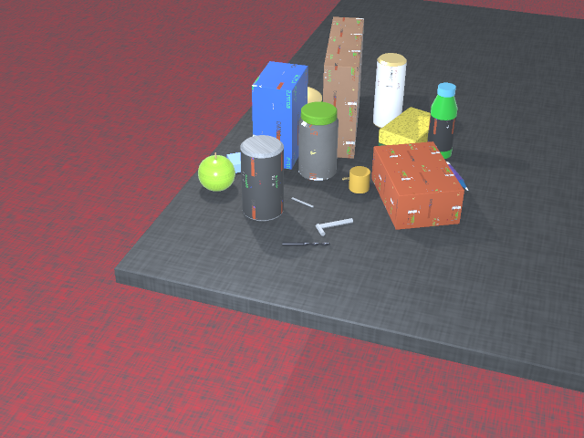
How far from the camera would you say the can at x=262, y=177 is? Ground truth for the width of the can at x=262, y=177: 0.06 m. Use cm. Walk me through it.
Actual size = 6.0 cm, as given
Edges: (241, 178), (283, 178)
Size in pixels = 283 − 241 = 42 px
Focal length ≈ 820 px
Distance from the camera = focal length × actual size ÷ size in pixels = 820 × 6.0 ÷ 42 = 117.1 cm
